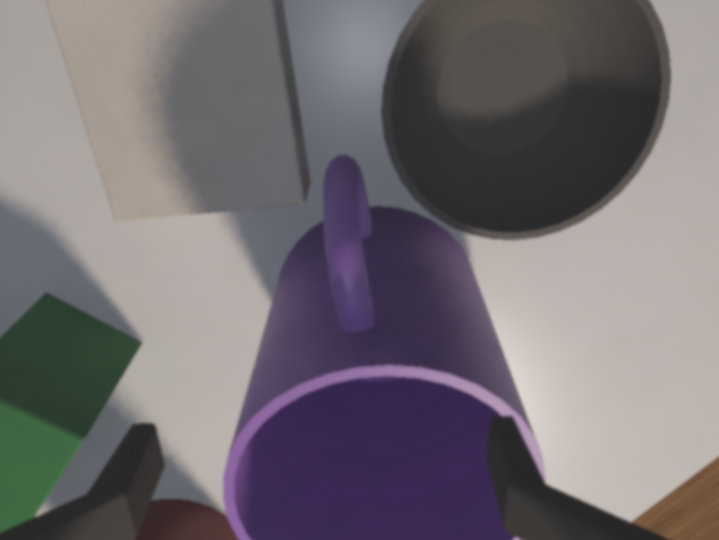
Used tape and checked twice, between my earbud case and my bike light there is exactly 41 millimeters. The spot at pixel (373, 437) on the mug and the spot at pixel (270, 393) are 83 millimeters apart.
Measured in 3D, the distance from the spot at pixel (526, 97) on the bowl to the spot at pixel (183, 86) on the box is 99 millimeters.
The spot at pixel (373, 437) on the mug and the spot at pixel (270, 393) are 83 millimeters apart.
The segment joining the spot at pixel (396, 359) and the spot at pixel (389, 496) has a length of 75 millimeters.
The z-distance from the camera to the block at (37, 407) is 174 millimeters.
